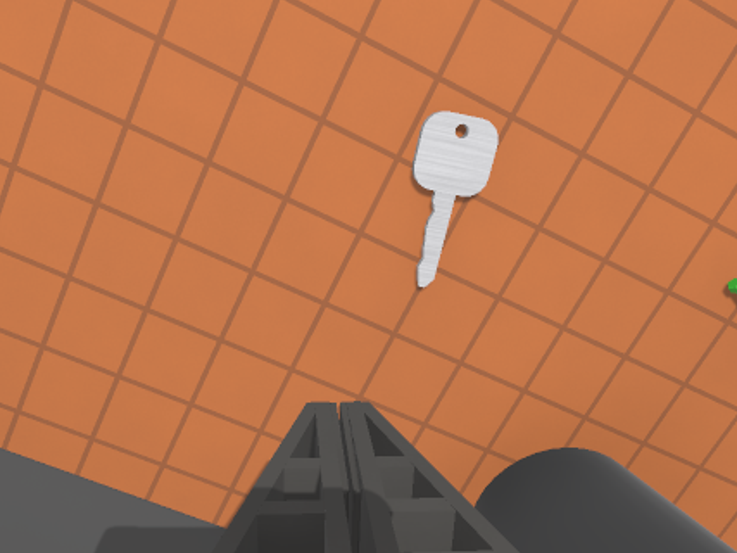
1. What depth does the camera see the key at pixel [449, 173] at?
about 8 in
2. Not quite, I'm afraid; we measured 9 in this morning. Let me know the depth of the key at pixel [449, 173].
9 in
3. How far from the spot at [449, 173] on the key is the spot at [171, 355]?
about 5 in
